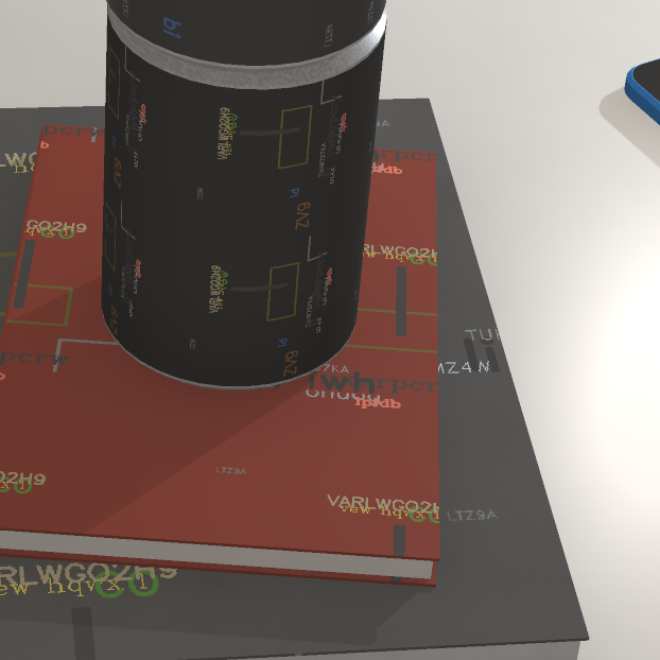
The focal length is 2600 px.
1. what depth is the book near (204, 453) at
27.9 in
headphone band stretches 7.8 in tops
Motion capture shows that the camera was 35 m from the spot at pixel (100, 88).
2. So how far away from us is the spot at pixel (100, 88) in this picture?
Roughly 34.9 in. The 35 m figure must have the wrong number or unit.
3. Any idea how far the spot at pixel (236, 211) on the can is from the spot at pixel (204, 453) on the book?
2.8 in
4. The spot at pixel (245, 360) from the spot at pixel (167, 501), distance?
1.9 in
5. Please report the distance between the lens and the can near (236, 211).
26.9 in
